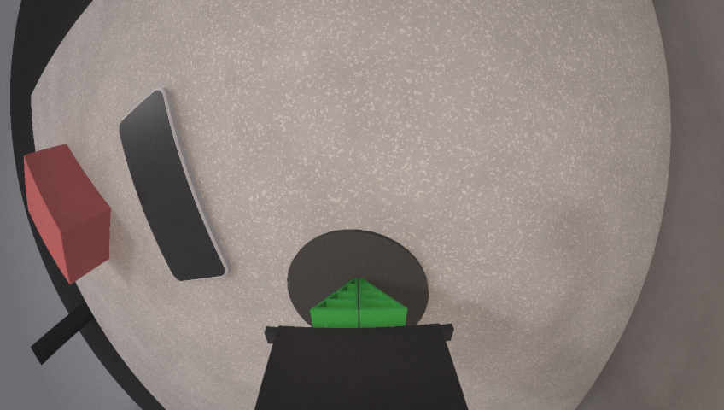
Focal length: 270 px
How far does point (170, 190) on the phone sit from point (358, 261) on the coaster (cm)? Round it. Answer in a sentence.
Between point (358, 261) on the coaster and point (170, 190) on the phone, the distance is 15 cm.
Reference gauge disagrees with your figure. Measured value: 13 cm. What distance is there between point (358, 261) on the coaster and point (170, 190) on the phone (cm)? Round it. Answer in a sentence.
Between point (358, 261) on the coaster and point (170, 190) on the phone, the distance is 13 cm.
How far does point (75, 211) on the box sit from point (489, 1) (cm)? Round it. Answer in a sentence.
A straight line from point (75, 211) on the box to point (489, 1) would be 33 cm long.
